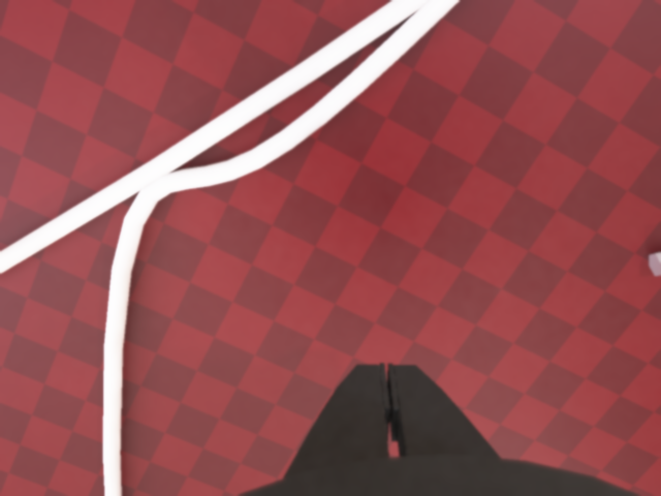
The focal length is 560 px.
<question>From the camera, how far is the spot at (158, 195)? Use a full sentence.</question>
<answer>The distance between the lens and the spot at (158, 195) is 6 inches.</answer>
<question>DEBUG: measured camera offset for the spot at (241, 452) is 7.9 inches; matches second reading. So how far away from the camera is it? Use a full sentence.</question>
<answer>Relative to the camera, the spot at (241, 452) sits at a depth of 7.9 inches.</answer>
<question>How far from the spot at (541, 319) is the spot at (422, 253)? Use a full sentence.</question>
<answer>The Euclidean distance from the spot at (422, 253) to the spot at (541, 319) measures 1.8 inches.</answer>
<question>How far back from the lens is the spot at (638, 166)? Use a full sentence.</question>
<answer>The spot at (638, 166) sits 6.4 inches from the camera.</answer>
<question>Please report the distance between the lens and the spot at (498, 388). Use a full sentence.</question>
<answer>Relative to the camera, the spot at (498, 388) sits at a depth of 7.5 inches.</answer>
